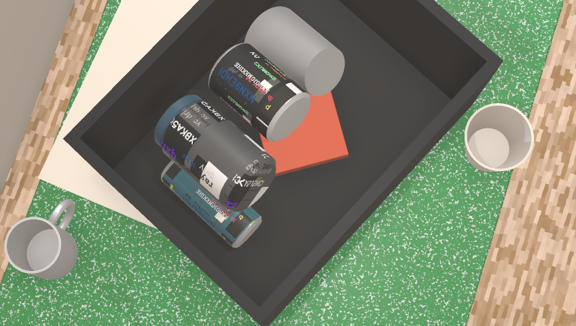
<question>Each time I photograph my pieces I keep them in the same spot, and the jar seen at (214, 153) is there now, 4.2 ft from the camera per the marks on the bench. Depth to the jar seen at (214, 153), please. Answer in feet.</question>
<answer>4.2 ft</answer>
